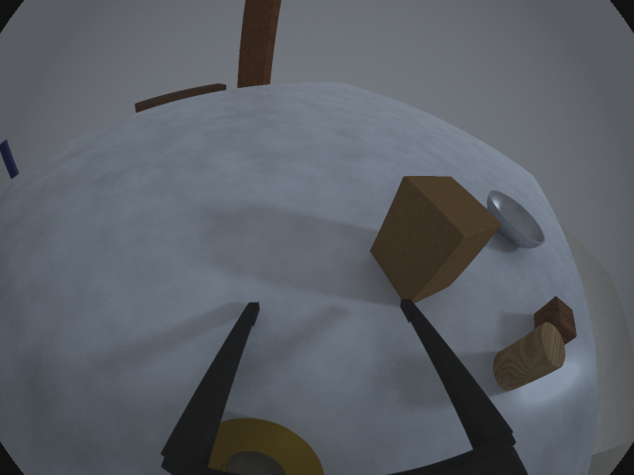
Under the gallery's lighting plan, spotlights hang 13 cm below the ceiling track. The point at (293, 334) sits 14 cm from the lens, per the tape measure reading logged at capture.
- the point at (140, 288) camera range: 13.7 cm
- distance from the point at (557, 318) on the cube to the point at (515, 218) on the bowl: 22.1 cm
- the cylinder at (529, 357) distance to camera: 10 cm
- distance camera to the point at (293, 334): 14 cm
